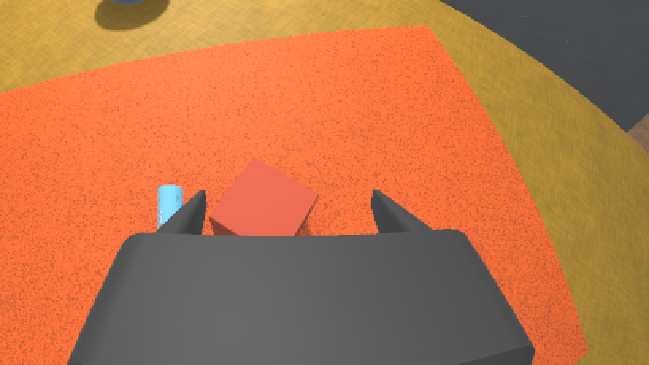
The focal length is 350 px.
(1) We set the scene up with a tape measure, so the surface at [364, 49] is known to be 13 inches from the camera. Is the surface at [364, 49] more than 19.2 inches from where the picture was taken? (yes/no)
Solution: No
